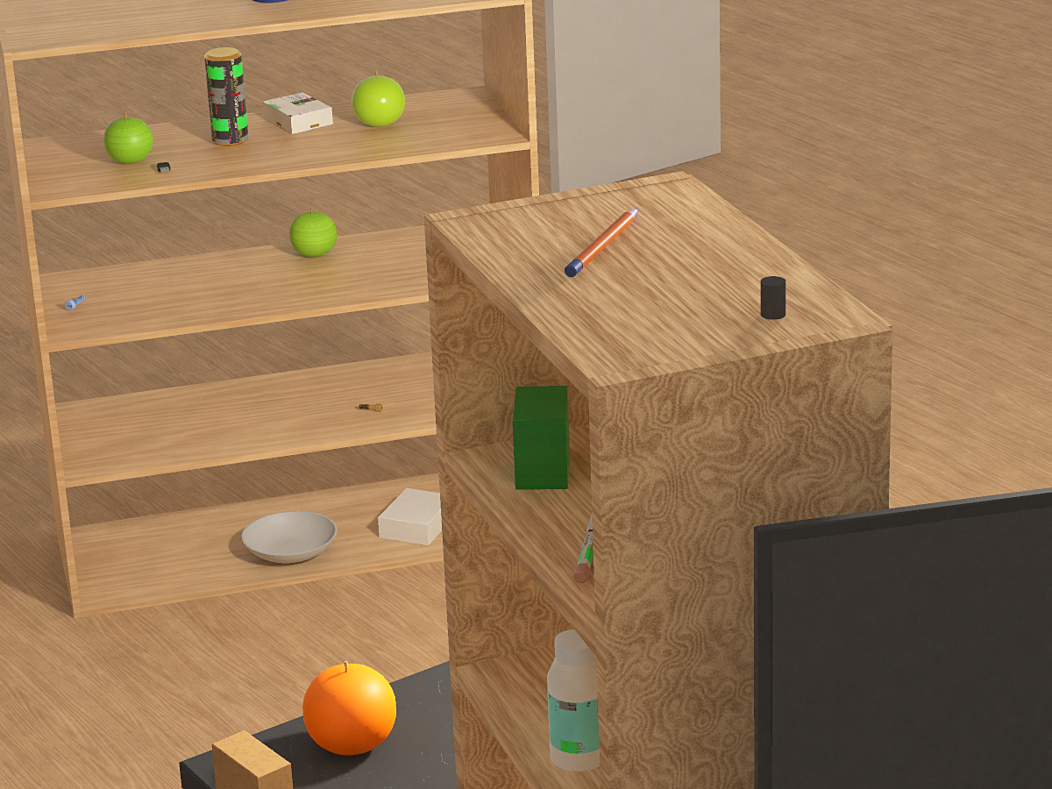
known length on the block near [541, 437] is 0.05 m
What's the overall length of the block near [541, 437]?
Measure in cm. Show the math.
Actual span = 5.0 cm (from the question)
Answer: 5.0 cm
